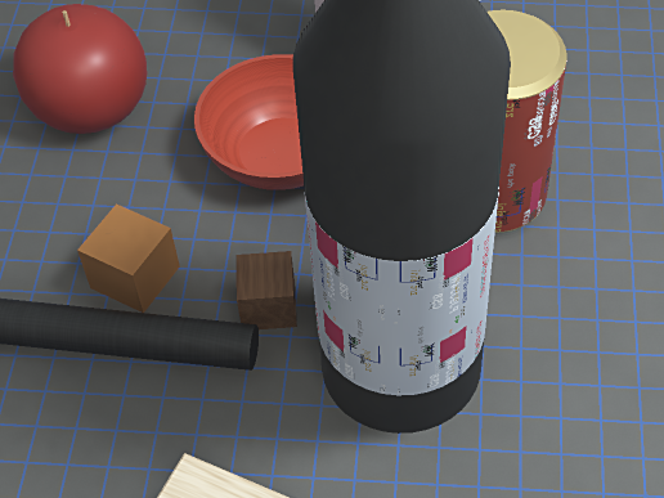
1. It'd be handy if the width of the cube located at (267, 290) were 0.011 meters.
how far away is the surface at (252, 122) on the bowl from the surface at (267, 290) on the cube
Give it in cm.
14.8 cm
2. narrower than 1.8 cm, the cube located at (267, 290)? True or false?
False
